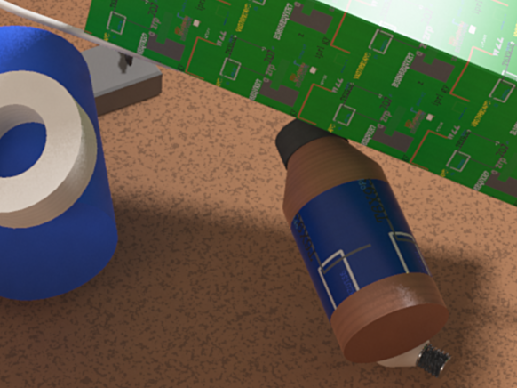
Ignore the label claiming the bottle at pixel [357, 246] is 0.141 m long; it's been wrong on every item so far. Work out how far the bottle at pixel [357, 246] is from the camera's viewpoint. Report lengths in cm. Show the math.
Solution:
Real span ≈ 11.0 cm
Opposite edges: (299, 119), (404, 352)
Span in the image = √((404 − 299)² + (352 − 119)²) = 256 px
Focal length ≈ 1710 px
Distance from the camera = focal length × real span ÷ span in the image = 1710 × 11.0 ÷ 256 = 73.5 cm
